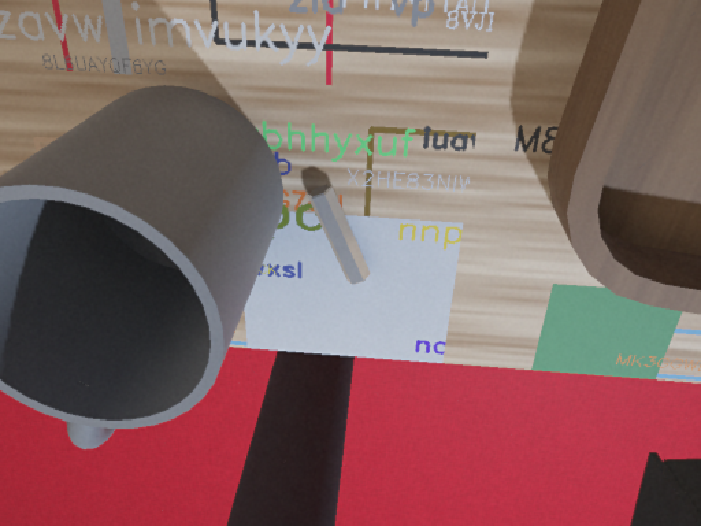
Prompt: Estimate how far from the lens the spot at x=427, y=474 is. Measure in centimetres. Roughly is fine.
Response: About 143 centimeters

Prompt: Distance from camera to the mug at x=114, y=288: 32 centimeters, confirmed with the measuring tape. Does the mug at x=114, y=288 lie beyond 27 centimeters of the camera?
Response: Yes

